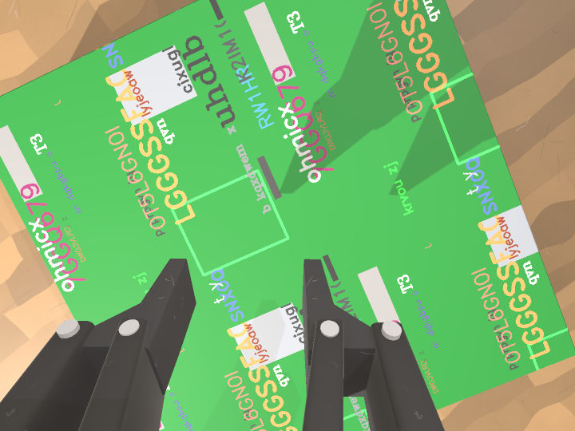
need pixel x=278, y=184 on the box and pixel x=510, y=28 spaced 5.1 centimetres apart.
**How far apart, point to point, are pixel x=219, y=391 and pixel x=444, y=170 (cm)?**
Roughly 14 centimetres

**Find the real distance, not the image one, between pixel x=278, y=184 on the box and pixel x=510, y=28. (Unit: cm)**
Roughly 14.7 centimetres

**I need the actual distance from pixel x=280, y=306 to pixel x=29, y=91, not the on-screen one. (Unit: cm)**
Roughly 14 centimetres

